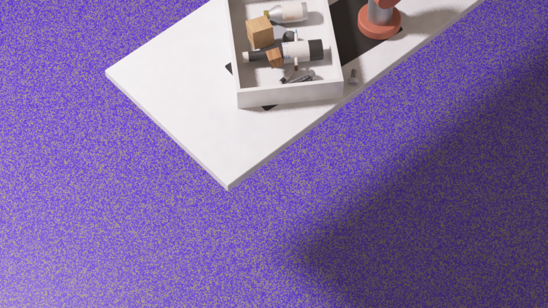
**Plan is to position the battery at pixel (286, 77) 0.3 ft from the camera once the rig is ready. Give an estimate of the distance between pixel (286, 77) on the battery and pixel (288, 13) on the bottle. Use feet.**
0.7

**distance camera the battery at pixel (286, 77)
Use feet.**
12

